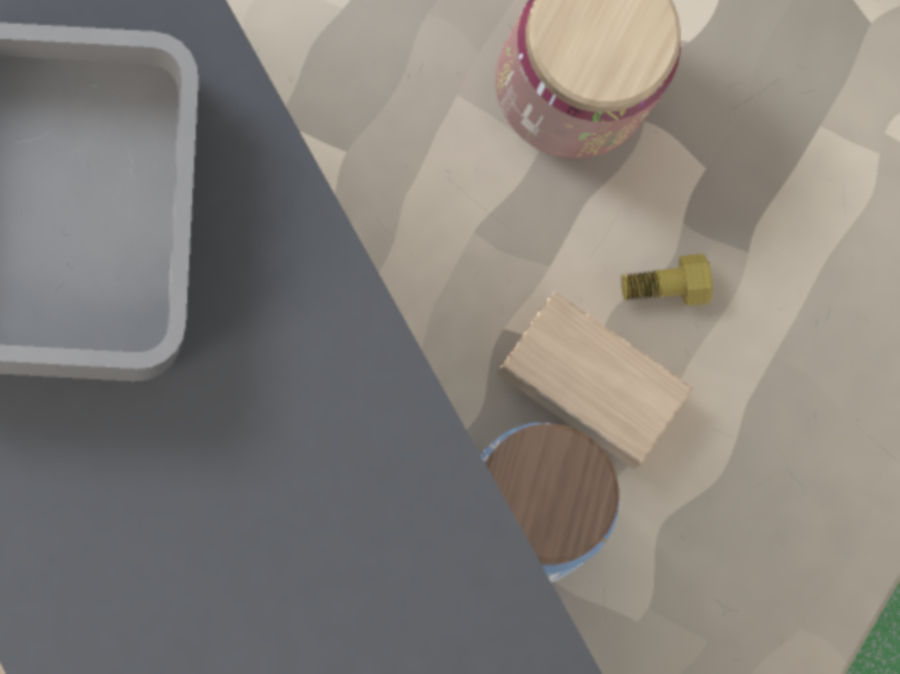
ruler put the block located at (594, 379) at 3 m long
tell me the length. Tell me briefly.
I think there's been a mix-up: it looks like 0.07 m, not 3 m.
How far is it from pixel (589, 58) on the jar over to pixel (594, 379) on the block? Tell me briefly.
About 0.15 m, straight-line.
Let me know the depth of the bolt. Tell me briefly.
About 1.9 m from the camera.
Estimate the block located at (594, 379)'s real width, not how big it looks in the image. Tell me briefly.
The block located at (594, 379): about 0.04 m.
